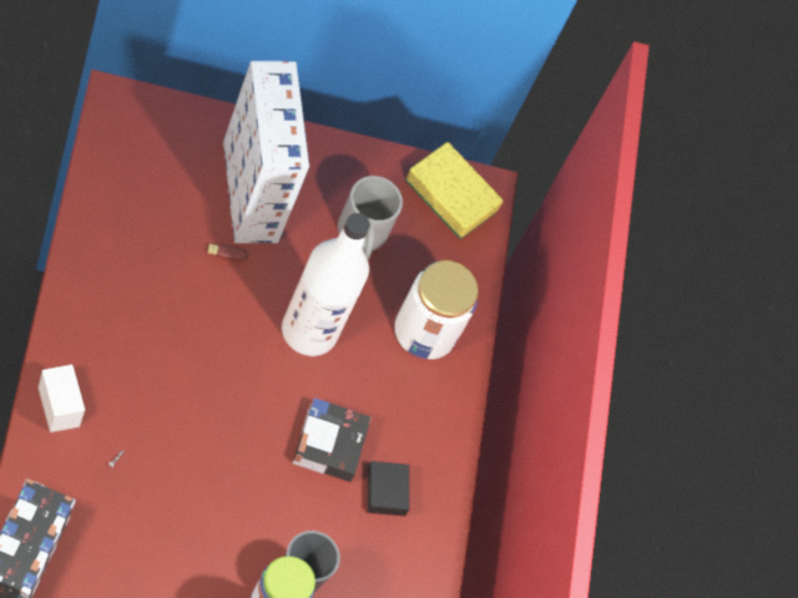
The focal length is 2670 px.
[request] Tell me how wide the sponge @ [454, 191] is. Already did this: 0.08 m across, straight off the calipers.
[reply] You said it's 0.08 m.
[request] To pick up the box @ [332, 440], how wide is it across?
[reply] 0.08 m
